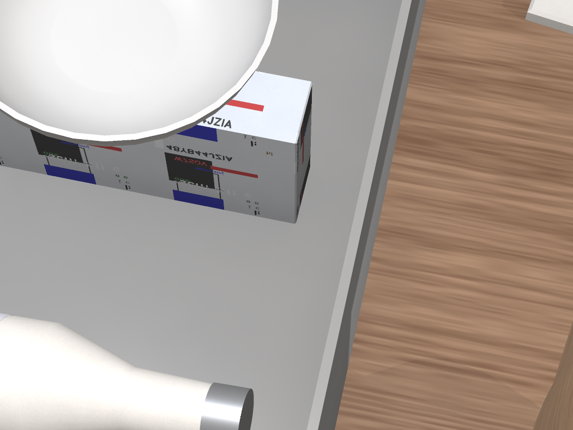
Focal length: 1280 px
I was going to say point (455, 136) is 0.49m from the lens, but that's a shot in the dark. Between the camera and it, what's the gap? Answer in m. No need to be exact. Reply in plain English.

The z-distance from the camera to point (455, 136) is 0.74m.

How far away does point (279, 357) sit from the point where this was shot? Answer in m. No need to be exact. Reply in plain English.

The distance from the camera to point (279, 357) is 0.68m.

